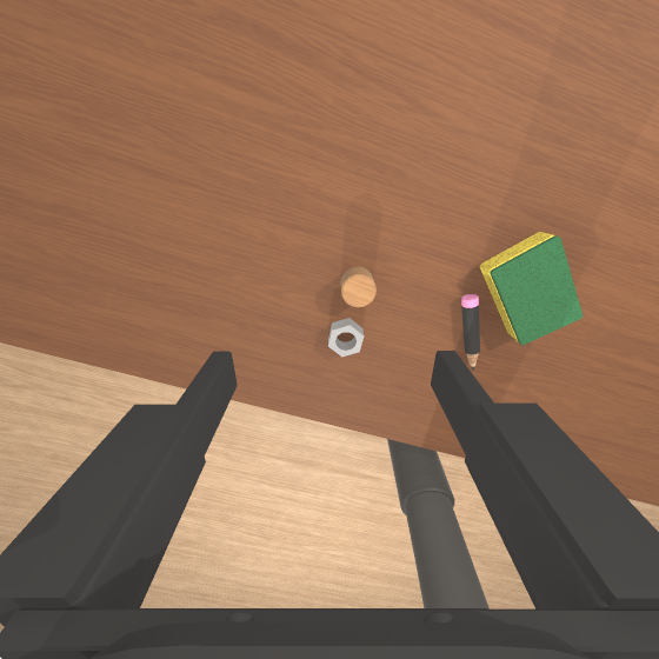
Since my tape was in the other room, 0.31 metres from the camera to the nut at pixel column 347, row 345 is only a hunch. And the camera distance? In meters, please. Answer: About 0.361 meters from the camera.
